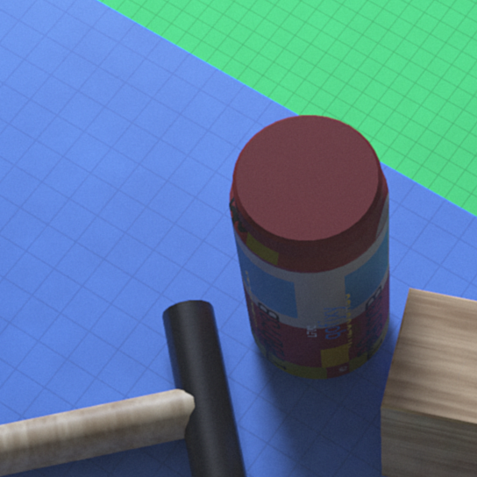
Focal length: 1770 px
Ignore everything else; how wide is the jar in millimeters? It measures about 71 mm.
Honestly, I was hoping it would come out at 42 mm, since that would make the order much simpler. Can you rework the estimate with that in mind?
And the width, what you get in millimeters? Maybe 71 mm.
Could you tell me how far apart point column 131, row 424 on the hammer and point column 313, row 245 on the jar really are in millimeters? That's roughly 161 mm.
